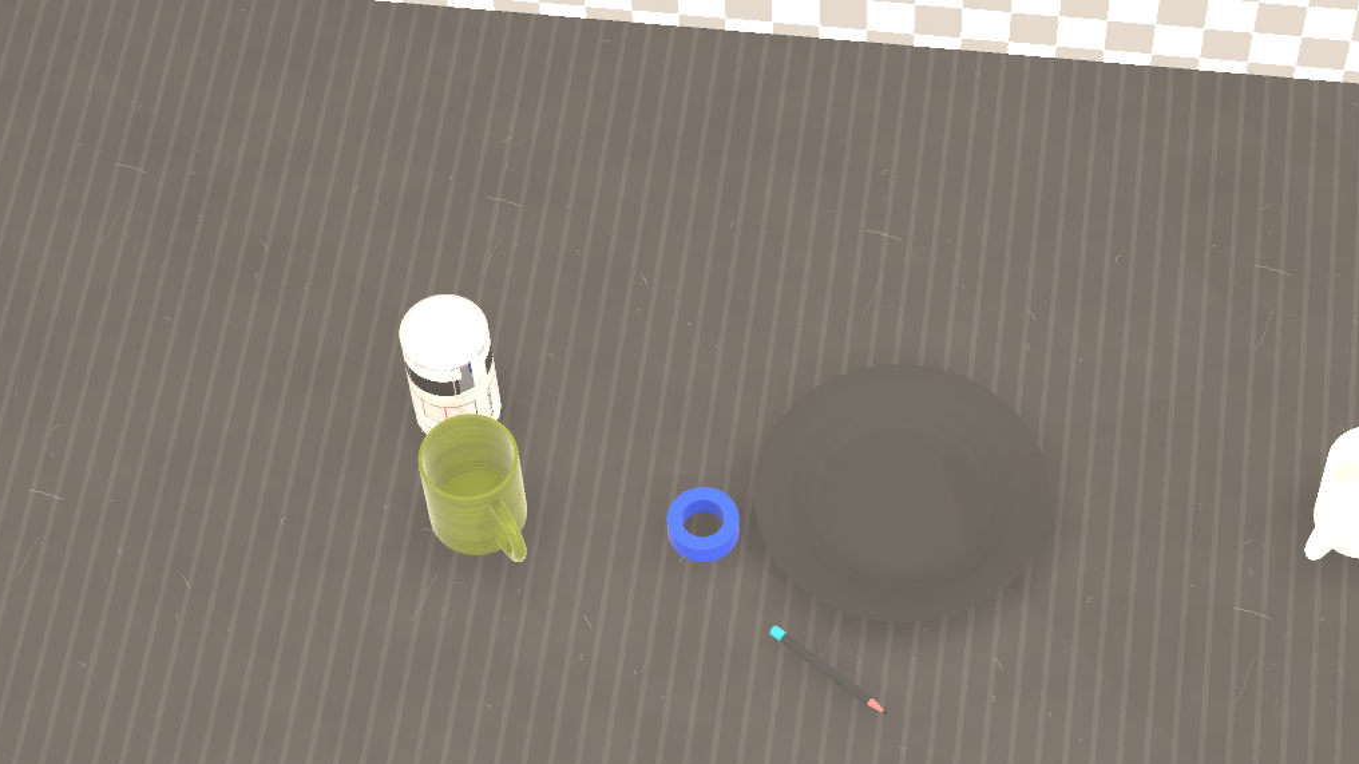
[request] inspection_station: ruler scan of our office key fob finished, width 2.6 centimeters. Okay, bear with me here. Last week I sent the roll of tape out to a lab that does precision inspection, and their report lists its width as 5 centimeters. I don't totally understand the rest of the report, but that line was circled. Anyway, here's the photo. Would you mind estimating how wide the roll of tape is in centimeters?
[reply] 5 centimeters
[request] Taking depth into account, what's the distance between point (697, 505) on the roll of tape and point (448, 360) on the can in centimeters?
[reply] 21 centimeters
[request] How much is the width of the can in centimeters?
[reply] 6 centimeters
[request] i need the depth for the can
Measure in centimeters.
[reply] 228 centimeters
